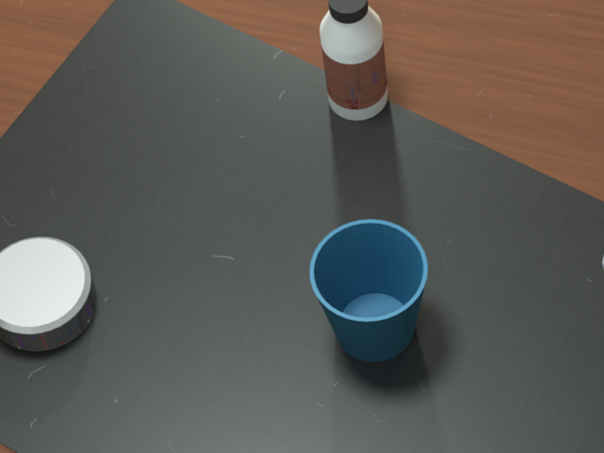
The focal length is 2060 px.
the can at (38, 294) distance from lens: 1.55 m
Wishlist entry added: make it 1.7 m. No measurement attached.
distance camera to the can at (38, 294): 1.55 m
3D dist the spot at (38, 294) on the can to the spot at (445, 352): 0.31 m
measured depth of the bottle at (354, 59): 1.59 m
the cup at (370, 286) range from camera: 1.56 m
